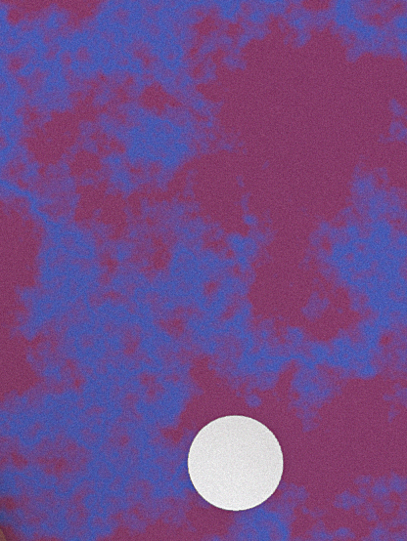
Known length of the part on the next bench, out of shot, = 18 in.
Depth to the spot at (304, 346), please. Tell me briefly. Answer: That's 16.1 in.
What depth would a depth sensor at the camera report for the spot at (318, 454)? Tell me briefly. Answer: 15.9 in or so.
